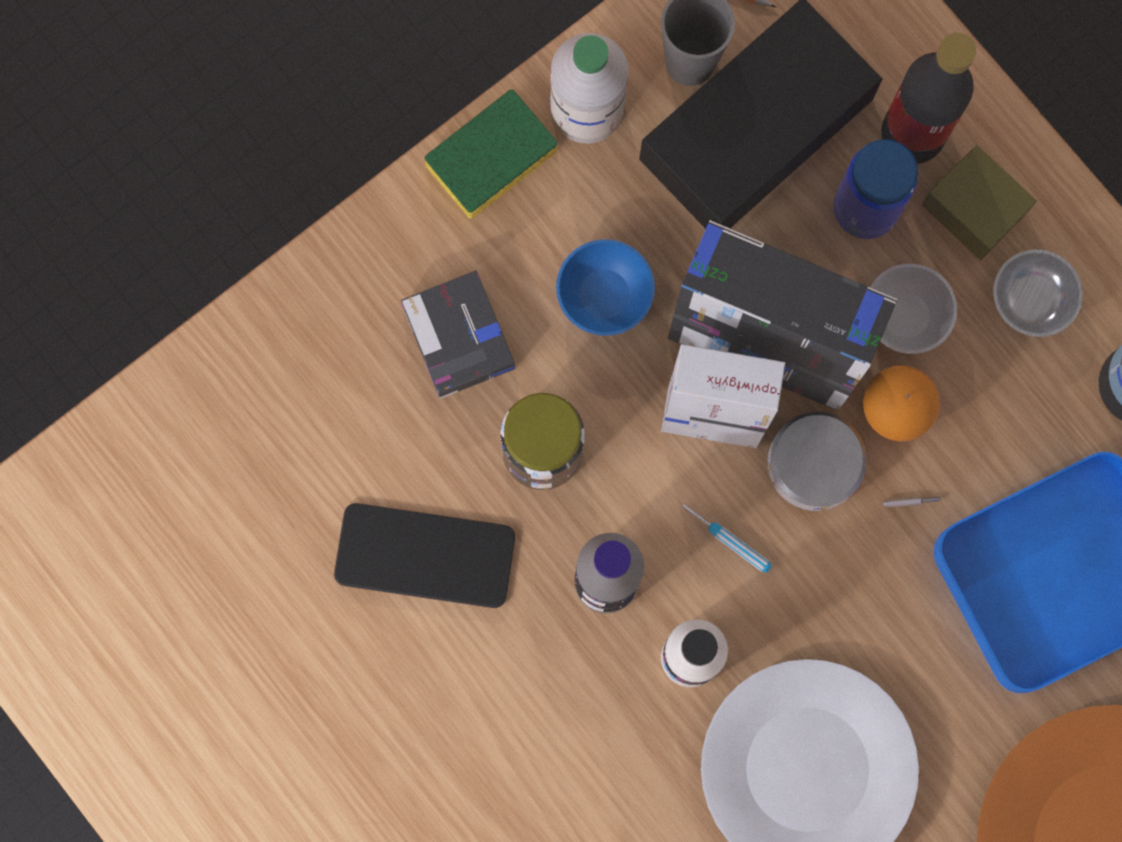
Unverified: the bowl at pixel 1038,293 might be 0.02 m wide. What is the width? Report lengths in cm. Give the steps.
Distance ≈ 211.8 cm
Edges: (993, 293), (1082, 293)
Size in pixels = 1082 − 993 = 89 px
Focal length ≈ 2360 px
Actual size = distance × size in pixels ÷ focal length = 211.8 × 89 ÷ 2360 = 8.0 cm
